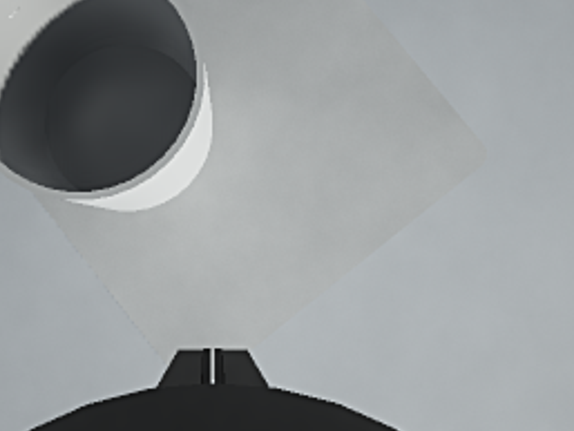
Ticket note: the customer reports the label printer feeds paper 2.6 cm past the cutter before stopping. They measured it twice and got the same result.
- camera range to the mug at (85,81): 31 cm
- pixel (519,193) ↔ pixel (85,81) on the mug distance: 23 cm
